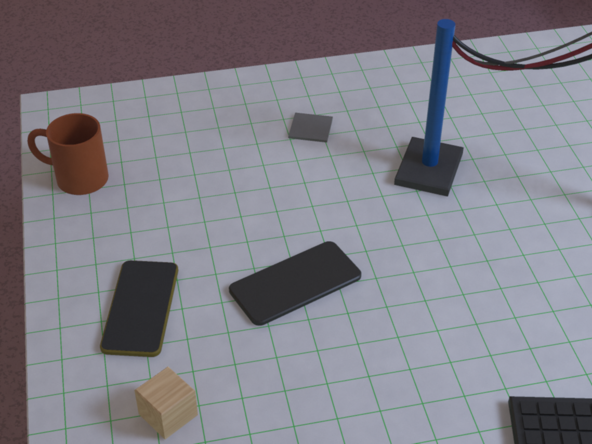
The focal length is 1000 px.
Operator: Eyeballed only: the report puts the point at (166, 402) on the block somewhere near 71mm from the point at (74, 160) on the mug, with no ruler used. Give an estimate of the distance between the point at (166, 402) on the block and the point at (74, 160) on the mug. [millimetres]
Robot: About 402mm.
